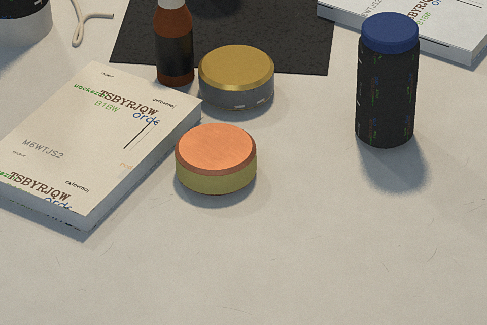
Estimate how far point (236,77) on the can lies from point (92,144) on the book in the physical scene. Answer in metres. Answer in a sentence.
I'd say 0.18 m.

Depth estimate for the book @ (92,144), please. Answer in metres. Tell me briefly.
About 1.5 m.

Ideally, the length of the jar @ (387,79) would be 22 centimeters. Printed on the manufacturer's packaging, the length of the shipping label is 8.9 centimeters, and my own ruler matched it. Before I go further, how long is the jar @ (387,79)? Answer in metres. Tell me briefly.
0.15 m end to end.

